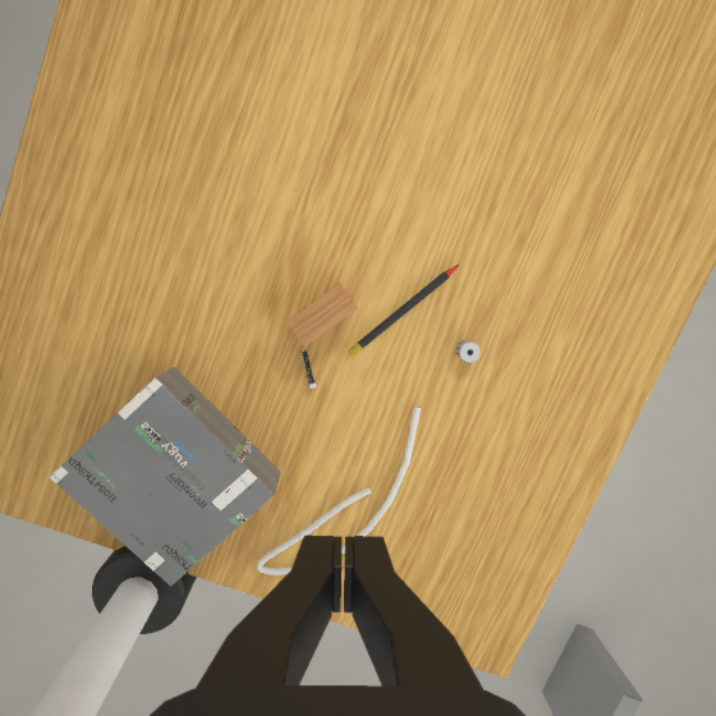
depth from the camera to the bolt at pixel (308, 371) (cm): 46.1
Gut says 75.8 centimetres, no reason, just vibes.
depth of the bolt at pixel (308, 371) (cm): 46.1
